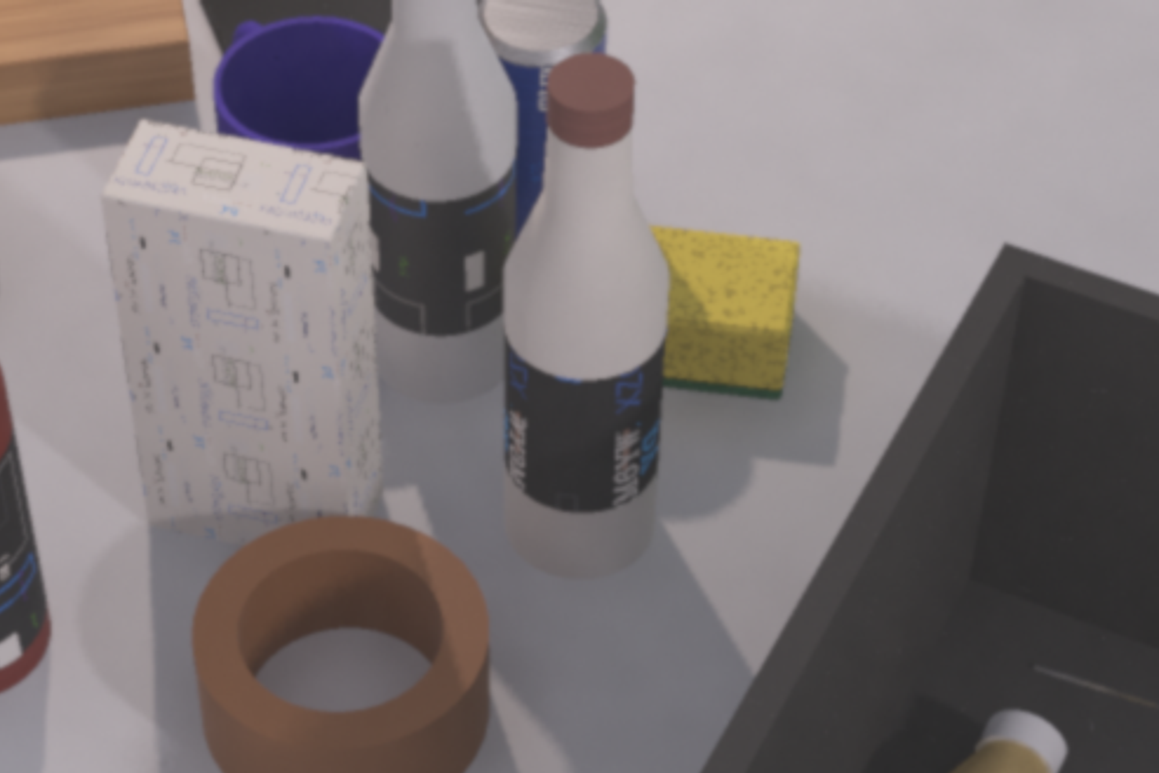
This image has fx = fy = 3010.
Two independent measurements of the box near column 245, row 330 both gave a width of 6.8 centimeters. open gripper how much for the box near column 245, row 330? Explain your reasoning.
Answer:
Actual size ≈ 6.8 cm (your figure)
There's nothing to calculate: the width is 6.8 cm.
